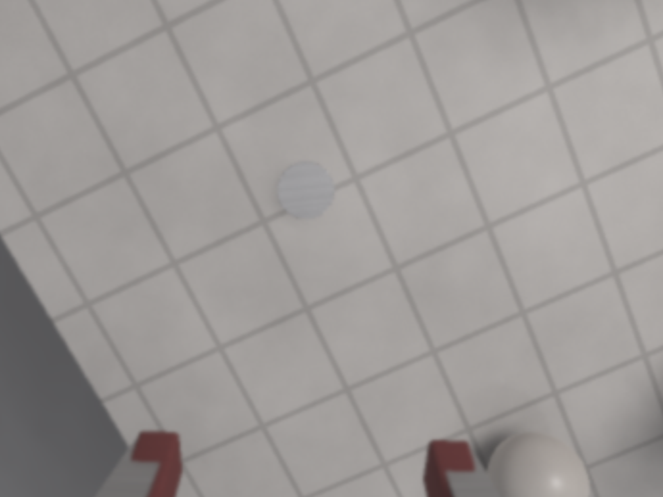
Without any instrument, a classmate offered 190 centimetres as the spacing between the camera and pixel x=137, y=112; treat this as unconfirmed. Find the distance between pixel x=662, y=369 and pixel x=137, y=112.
24.5 centimetres
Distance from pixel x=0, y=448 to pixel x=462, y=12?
71.3 centimetres
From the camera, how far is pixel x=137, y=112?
23.2 centimetres
